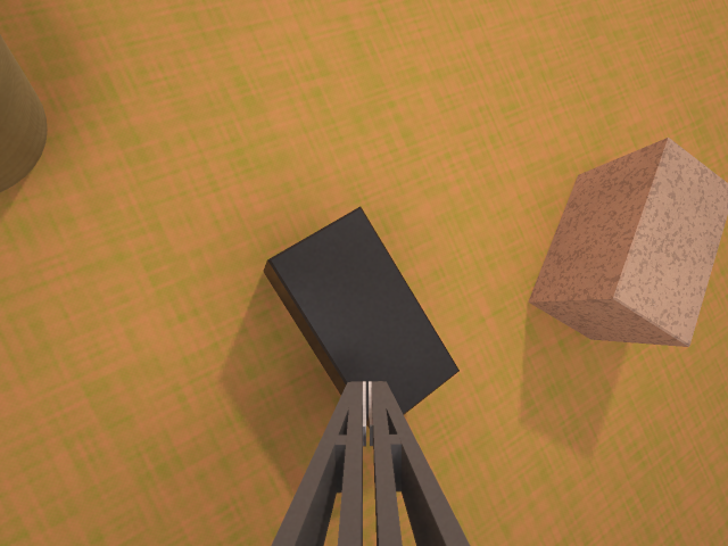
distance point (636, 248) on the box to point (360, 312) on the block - 12.9 cm
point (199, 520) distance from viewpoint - 17.4 cm
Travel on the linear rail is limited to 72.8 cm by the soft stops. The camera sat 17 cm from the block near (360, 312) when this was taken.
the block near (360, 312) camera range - 17 cm
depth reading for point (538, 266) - 25.6 cm
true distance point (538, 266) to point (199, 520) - 23.3 cm
